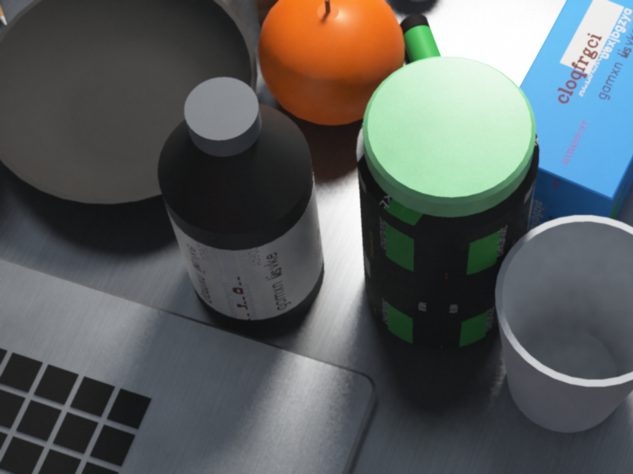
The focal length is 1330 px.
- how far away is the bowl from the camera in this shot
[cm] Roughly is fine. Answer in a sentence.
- Seen from the camera, the bowl lies at a depth of 72 cm.
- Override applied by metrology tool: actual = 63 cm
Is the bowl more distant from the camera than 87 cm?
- No.
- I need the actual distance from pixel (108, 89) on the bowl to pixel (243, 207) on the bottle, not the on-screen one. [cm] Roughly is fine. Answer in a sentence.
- Measured in 3D, the distance from pixel (108, 89) on the bowl to pixel (243, 207) on the bottle is 17 cm.
